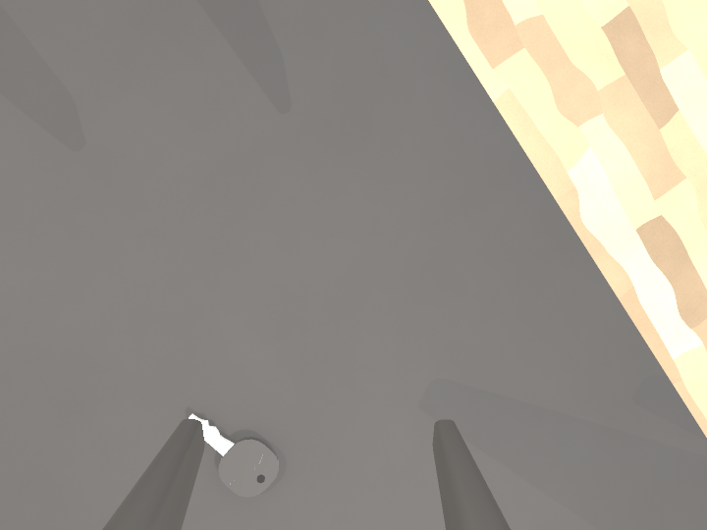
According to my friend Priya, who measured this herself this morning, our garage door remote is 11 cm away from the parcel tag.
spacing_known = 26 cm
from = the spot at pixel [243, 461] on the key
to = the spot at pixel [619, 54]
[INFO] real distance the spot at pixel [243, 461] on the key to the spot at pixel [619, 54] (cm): 26
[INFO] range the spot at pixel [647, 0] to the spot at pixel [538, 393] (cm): 20
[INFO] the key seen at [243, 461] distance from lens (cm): 24
